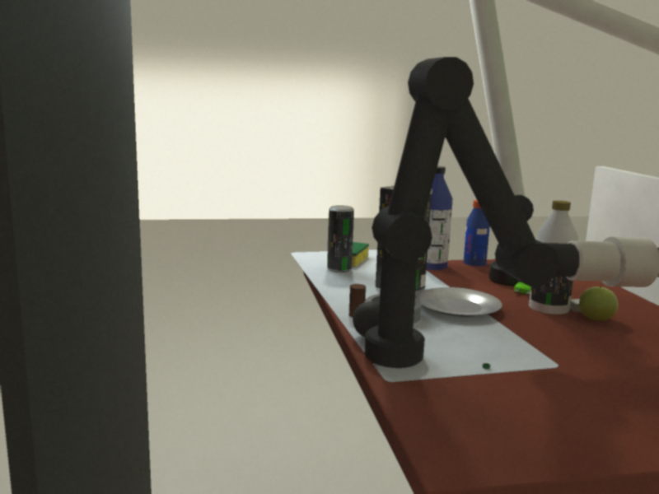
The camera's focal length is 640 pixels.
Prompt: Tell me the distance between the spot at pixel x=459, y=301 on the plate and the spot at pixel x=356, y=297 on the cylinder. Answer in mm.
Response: 213

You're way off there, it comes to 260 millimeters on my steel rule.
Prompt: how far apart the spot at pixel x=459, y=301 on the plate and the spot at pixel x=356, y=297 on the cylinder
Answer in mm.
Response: 260

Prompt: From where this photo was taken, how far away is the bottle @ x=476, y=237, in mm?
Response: 1693

